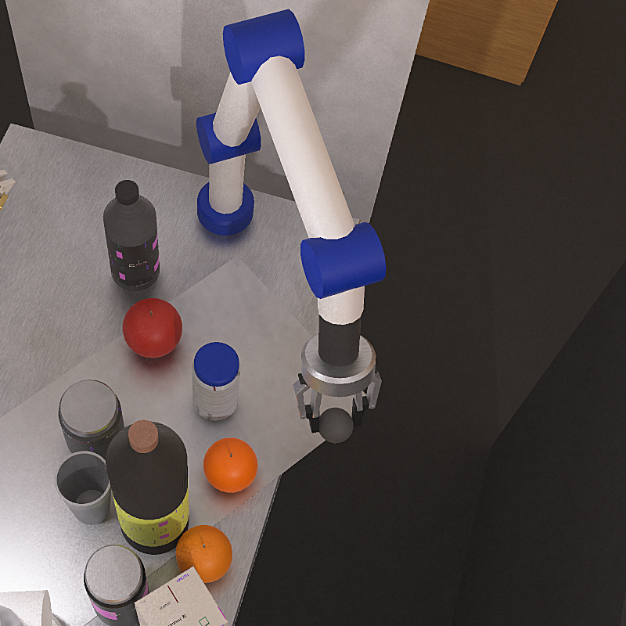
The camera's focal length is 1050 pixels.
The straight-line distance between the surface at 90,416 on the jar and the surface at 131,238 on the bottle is 0.24 meters.
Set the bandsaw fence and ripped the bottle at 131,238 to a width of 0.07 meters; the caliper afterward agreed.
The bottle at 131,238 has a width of 0.07 meters.
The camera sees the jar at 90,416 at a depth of 1.35 meters.
